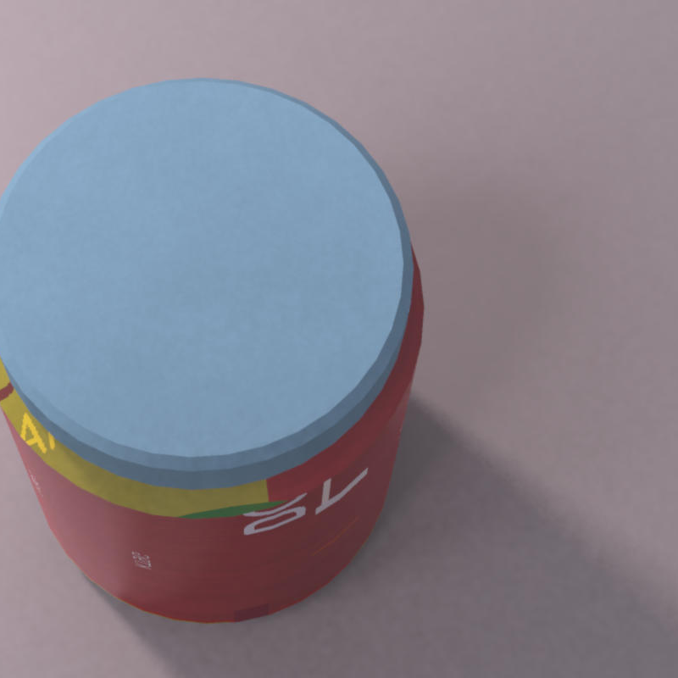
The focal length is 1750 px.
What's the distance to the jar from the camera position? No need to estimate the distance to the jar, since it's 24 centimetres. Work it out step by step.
Distance ≈ 24.0 cm (your figure)
There's nothing to calculate: the depth is 24.0 cm.
